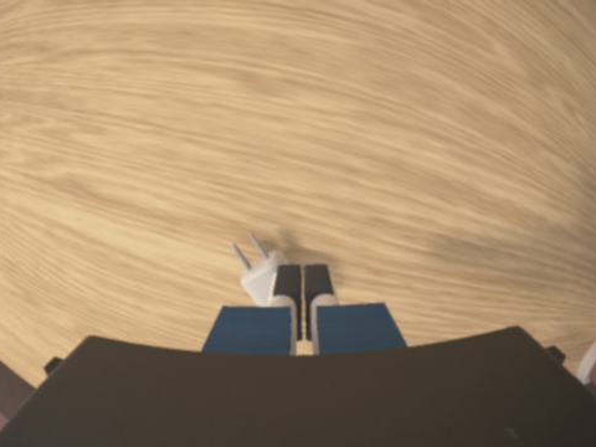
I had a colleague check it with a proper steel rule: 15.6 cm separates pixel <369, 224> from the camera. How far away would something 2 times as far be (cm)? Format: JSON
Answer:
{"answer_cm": 31.2}
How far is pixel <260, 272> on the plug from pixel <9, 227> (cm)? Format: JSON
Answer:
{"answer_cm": 24.1}
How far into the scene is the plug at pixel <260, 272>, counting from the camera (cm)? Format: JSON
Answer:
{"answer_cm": 13.7}
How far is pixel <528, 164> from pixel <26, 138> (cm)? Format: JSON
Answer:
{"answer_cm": 37.3}
